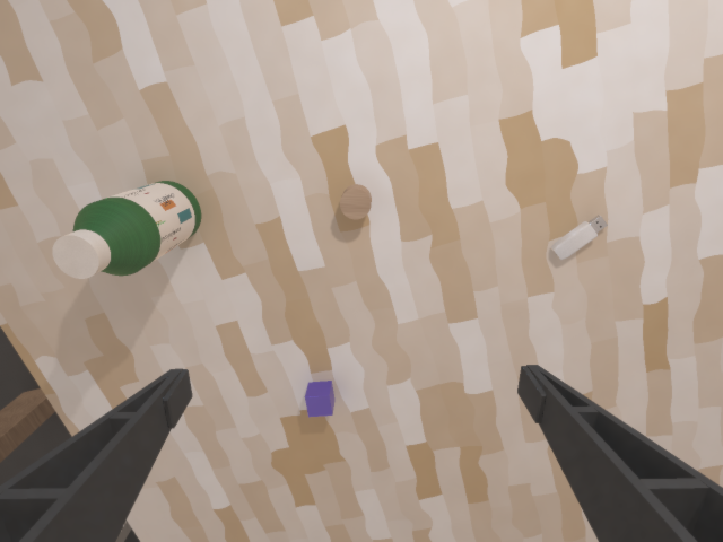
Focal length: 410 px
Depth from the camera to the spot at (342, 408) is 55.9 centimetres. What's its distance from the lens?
55.9 centimetres
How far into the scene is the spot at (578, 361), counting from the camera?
52 centimetres
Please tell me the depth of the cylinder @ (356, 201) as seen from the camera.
42.9 centimetres
